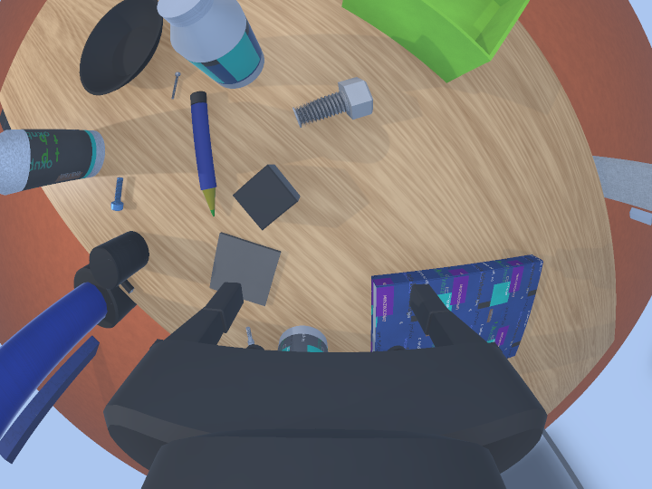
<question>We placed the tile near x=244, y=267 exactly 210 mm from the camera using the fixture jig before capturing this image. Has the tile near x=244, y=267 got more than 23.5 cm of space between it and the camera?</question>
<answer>no</answer>
